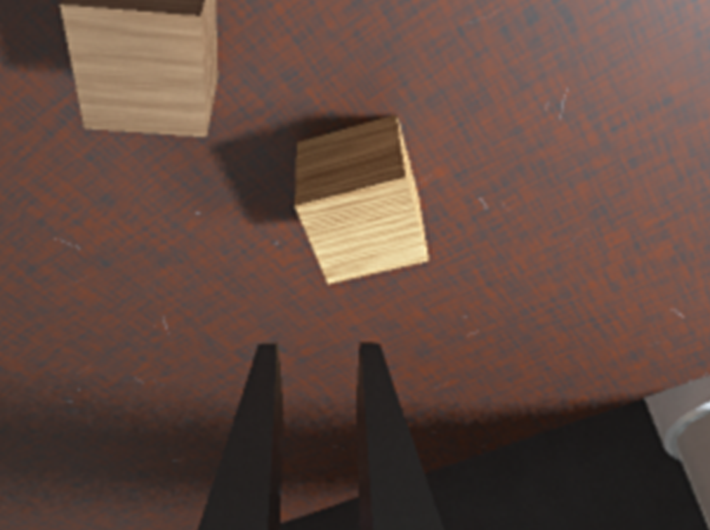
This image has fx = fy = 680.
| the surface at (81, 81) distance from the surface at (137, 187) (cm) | 9.5 |
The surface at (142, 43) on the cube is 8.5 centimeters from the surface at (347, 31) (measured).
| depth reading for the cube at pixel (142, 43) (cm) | 23.3 |
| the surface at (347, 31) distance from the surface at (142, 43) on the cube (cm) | 8.5 |
